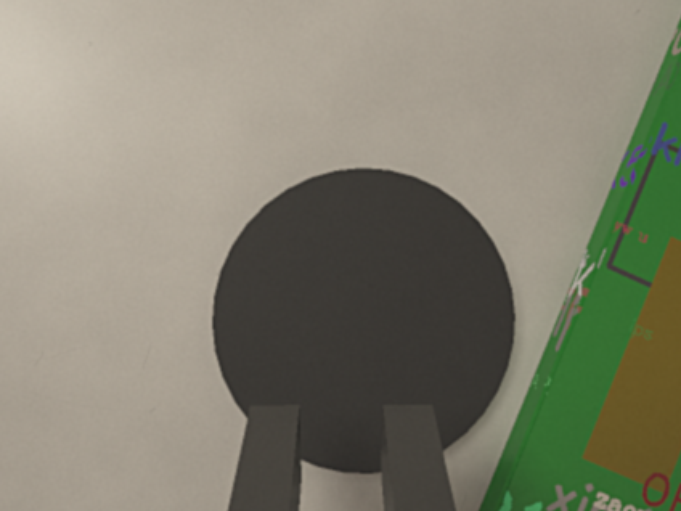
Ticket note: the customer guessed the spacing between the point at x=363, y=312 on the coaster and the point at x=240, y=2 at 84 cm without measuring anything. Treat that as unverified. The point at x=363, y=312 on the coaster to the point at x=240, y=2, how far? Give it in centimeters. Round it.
10 cm
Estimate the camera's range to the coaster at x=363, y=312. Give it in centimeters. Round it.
18 cm
